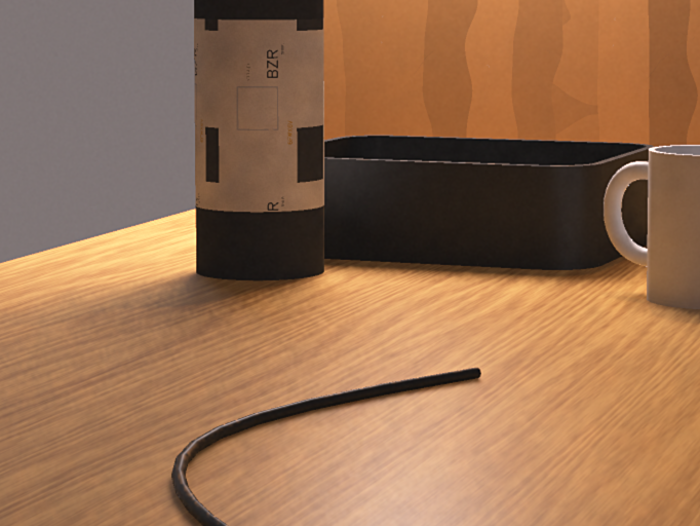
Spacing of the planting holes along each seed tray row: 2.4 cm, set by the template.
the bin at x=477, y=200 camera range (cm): 143.5
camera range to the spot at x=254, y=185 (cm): 137.4
